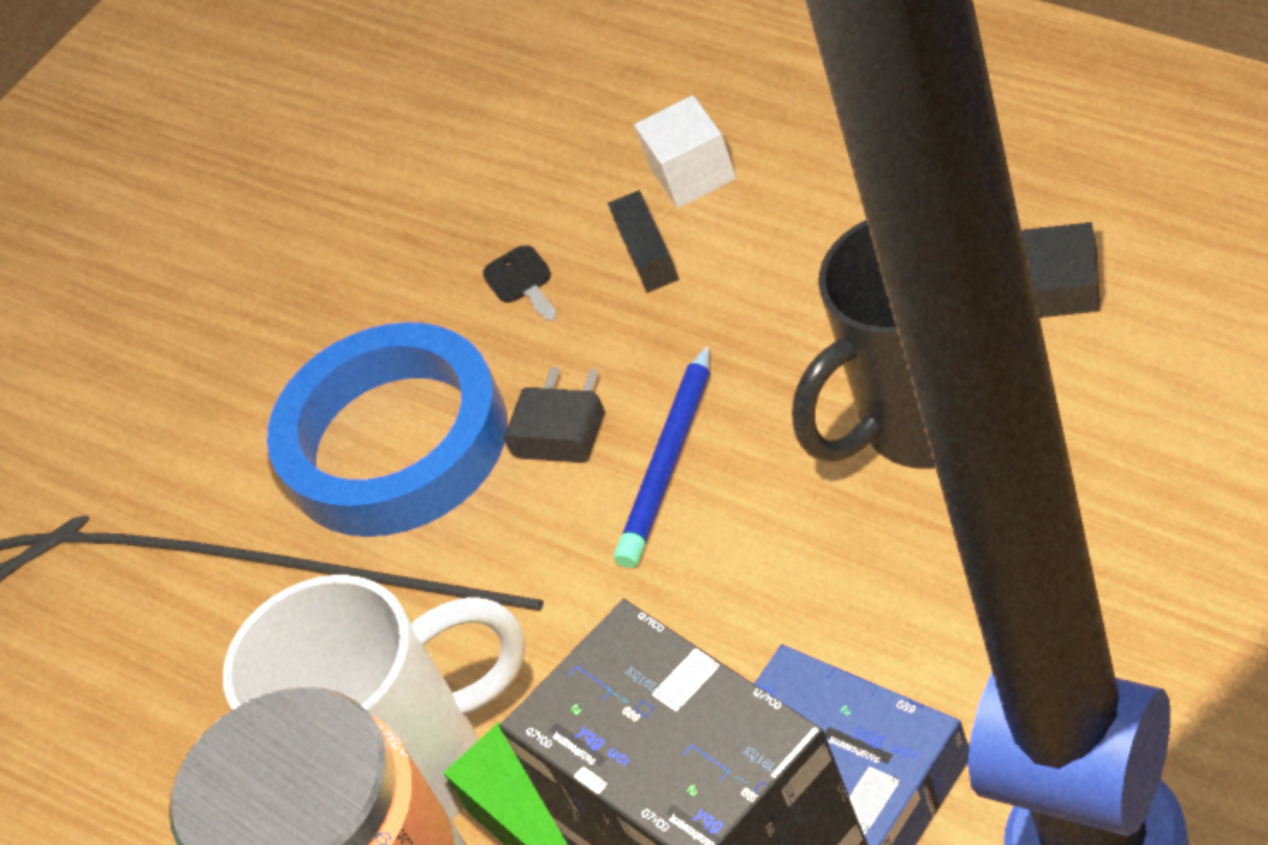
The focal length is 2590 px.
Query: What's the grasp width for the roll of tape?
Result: 0.103 m
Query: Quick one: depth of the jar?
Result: 0.896 m
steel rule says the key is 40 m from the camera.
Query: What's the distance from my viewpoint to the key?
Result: I think there's been a mix-up: it looks like 1.231 m, not 40 m.
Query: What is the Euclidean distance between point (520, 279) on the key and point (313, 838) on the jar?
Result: 0.395 m
